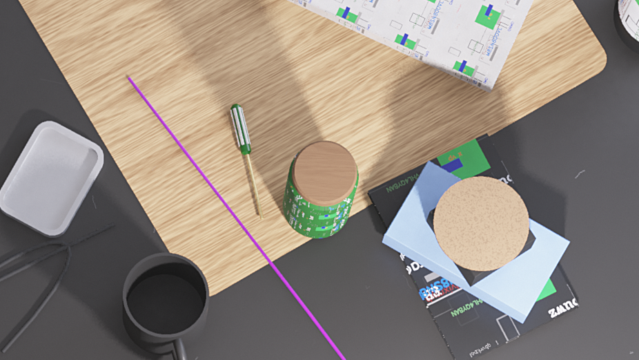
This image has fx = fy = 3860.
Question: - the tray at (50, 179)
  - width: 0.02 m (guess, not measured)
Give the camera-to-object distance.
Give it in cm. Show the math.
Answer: Physical span ≈ 7.7 cm
Edge pixels: (17, 160), (84, 198)
Span in pixels = √((84 − 17)² + (198 − 160)²) = 77 px
Depth = focal length × physical span ÷ span in pixels = 3860 × 7.7 ÷ 77 = 386.0 cm
